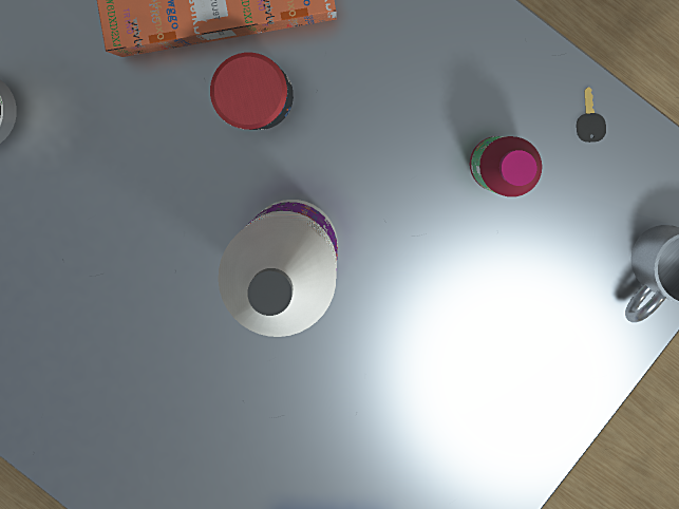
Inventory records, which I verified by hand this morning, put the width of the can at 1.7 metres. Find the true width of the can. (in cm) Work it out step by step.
1.7 metres can't be right, so I'll go by the picture.
Depth ≈ 90.3 cm
Endpoints: (210, 91), (293, 91)
Span in the image = 293 − 210 = 83 px
Focal length ≈ 1060 px
Real span = depth × span in the image ÷ focal length = 90.3 × 83 ÷ 1060 = 7.1 cm
